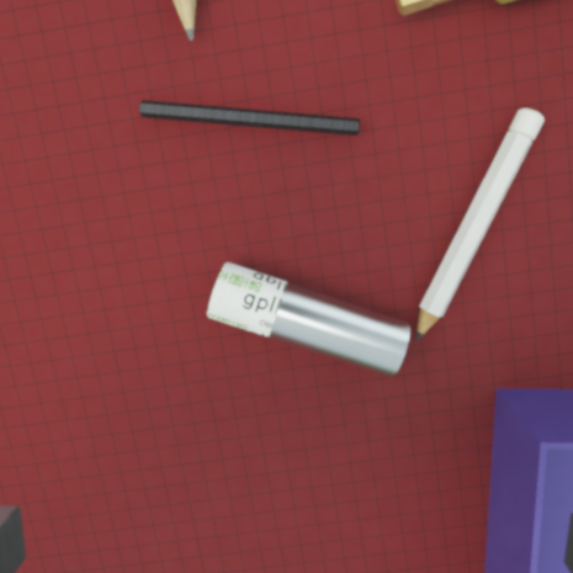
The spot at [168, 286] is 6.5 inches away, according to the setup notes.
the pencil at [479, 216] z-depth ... 5.8 inches
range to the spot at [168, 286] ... 6.5 inches
